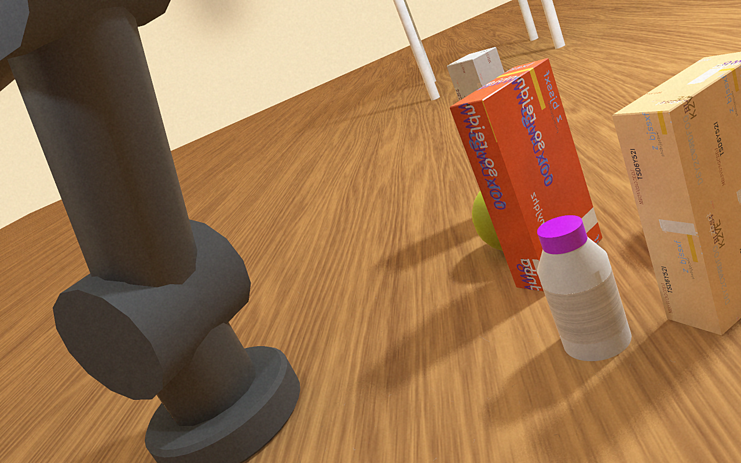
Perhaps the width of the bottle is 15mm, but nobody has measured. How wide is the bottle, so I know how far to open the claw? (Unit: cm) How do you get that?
Depth ≈ 37.2 cm
Edge pixels: (547, 299), (614, 277)
Size in pixels = sqrt((614 - 547)^2 + (299 - 277)^2) = 71 px
Focal length ≈ 550 px
Real size = depth * size in pixels / focal length = 37.2 * 71 / 550 = 4.8 cm
